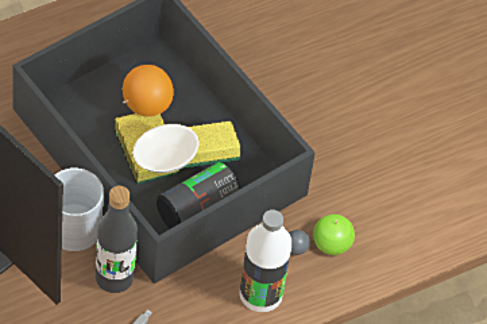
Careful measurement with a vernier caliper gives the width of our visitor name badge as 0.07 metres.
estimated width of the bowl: 0.1 metres.
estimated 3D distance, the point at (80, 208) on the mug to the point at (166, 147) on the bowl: 0.17 metres.
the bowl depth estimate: 3.52 metres.
